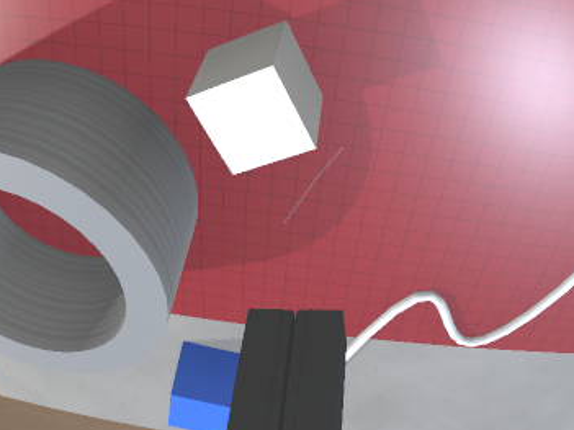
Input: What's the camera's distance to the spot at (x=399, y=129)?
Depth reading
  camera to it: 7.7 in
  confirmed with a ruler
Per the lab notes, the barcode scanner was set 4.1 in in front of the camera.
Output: 7.7 in.
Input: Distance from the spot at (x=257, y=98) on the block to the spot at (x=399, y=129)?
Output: About 2.2 in.
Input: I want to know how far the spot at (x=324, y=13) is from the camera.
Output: About 6.8 in.
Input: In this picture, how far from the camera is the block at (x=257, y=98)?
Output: About 6.4 in.
